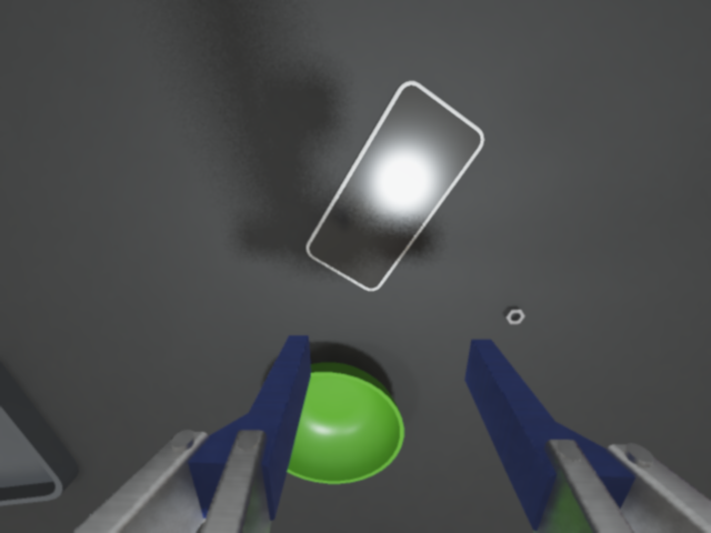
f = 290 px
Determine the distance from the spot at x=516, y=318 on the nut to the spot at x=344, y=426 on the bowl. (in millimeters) 194 mm
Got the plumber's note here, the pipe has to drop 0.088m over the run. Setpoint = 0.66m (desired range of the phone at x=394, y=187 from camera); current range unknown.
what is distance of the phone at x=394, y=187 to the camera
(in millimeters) 211 mm
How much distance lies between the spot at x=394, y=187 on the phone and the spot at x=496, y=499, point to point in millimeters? 370 mm
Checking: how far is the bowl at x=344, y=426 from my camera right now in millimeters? 297 mm
